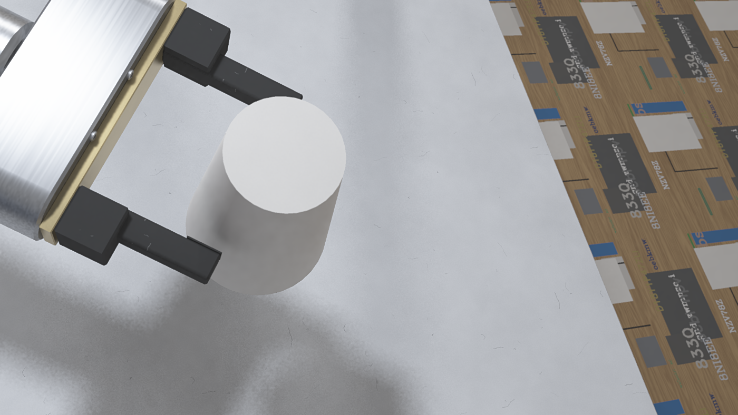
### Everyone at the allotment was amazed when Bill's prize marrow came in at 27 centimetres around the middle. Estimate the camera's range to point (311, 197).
40.1 centimetres

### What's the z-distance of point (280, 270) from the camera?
46.6 centimetres

